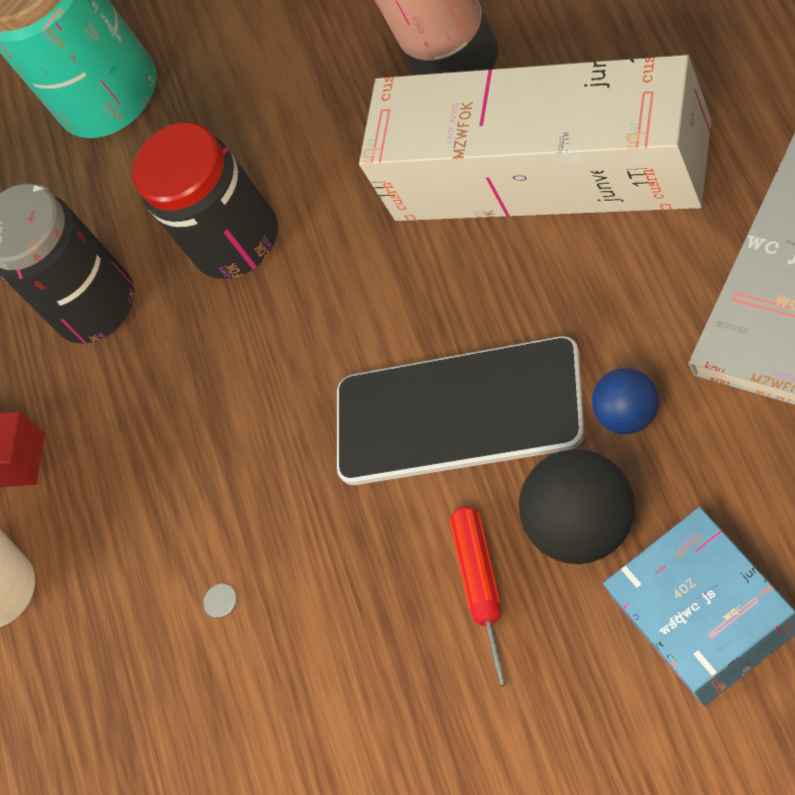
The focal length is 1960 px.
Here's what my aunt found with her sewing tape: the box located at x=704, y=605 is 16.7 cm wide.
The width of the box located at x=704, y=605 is 16.7 cm.
